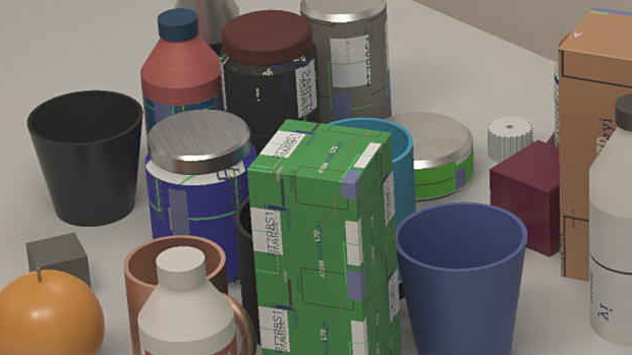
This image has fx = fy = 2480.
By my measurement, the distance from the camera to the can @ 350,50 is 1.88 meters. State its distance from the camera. 1.88 meters.
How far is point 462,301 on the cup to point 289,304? Approx. 0.12 meters.
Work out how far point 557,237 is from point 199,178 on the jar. Approx. 0.26 meters.
